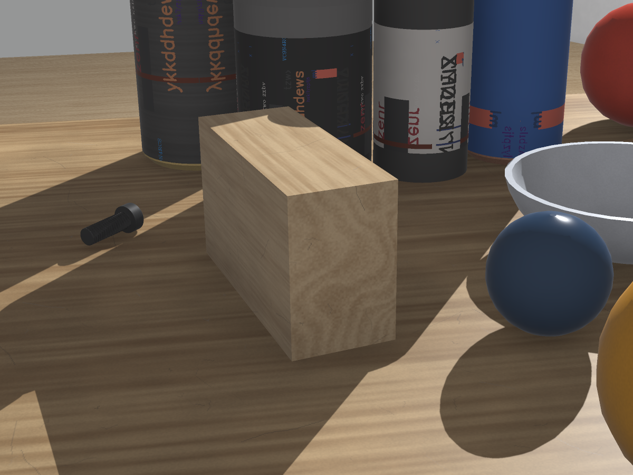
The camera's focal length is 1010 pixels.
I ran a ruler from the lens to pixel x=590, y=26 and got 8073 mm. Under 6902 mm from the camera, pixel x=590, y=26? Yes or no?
no
